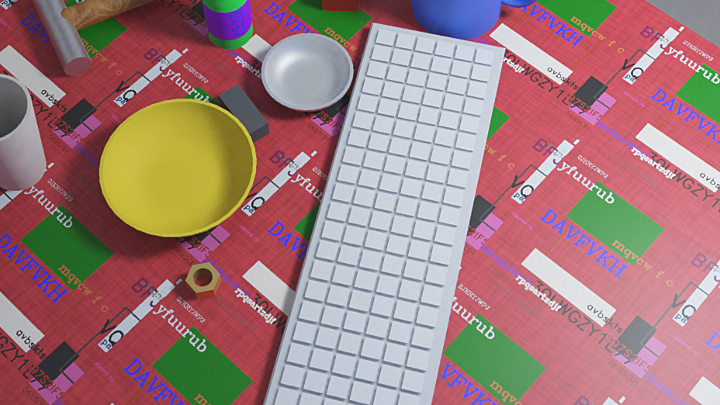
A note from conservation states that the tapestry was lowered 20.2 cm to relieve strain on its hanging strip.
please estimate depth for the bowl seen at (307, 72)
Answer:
Looks like 110.2 cm.
